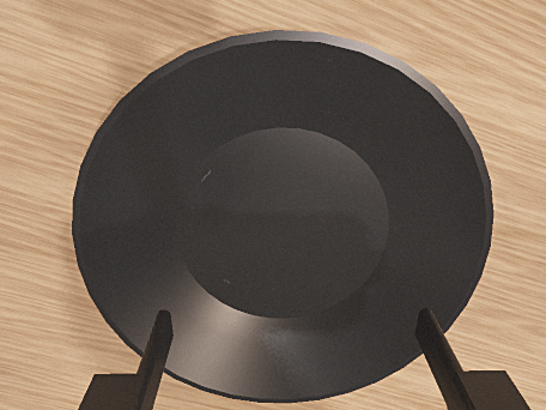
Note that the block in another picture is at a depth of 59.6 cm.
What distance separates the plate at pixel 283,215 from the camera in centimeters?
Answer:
20 cm.
